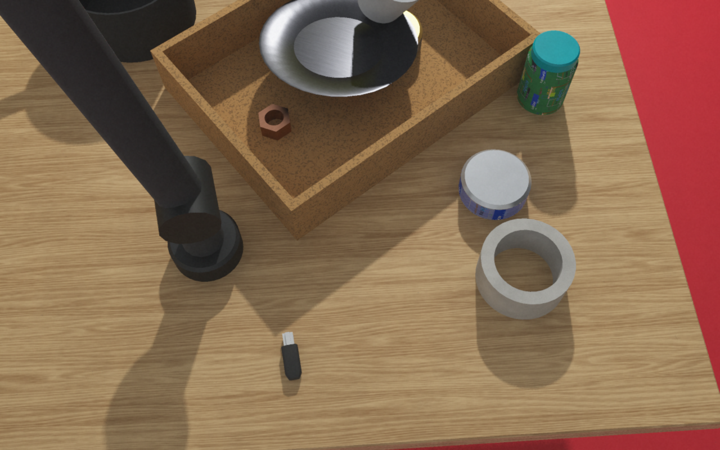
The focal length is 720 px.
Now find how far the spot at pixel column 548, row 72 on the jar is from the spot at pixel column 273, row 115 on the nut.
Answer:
About 35.2 centimetres.
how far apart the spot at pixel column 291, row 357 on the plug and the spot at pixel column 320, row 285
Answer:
About 9.6 centimetres.
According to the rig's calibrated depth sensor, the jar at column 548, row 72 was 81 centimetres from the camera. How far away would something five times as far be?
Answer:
405 centimetres.
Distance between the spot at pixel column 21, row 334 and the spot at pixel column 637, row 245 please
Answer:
About 67 centimetres.
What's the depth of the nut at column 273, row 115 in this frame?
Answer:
About 87 centimetres.
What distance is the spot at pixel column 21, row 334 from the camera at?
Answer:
About 75.7 centimetres.
